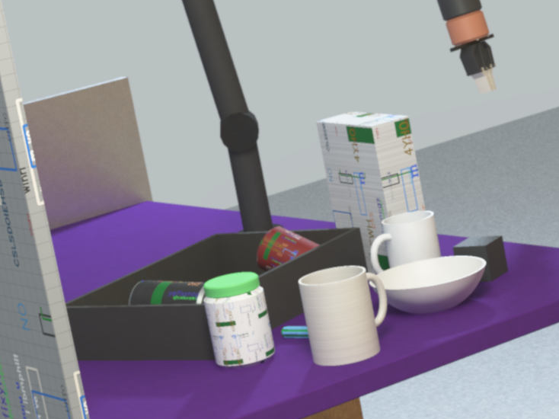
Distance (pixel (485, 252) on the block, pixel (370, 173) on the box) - 0.2m
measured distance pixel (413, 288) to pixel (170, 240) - 0.9m
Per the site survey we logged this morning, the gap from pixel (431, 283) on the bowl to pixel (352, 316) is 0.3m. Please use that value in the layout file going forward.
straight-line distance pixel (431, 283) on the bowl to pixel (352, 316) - 0.3m
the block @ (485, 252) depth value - 3.1m
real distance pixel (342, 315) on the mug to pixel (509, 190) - 5m
